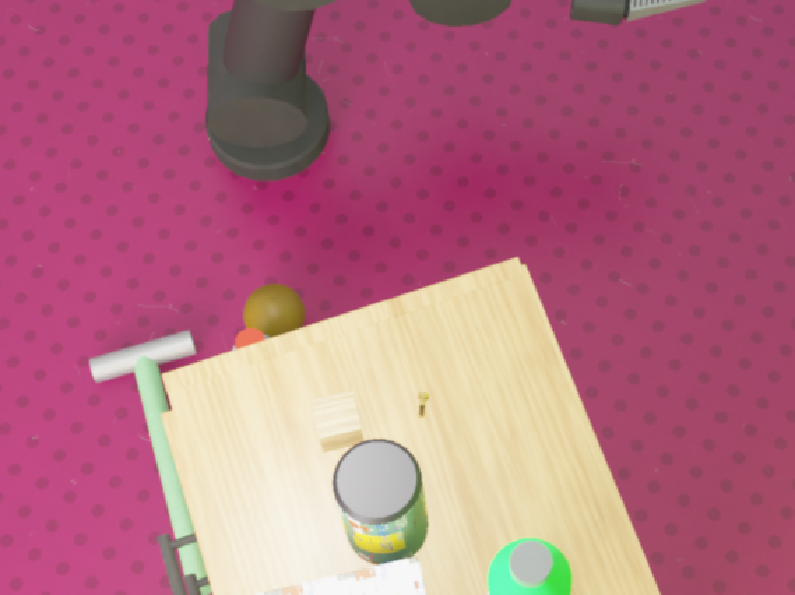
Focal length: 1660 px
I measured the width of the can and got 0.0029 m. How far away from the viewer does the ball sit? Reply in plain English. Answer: 1.765 m, roughly.
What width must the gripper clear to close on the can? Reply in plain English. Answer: 0.0029 m can't be right. It looks like about 0.063 m.
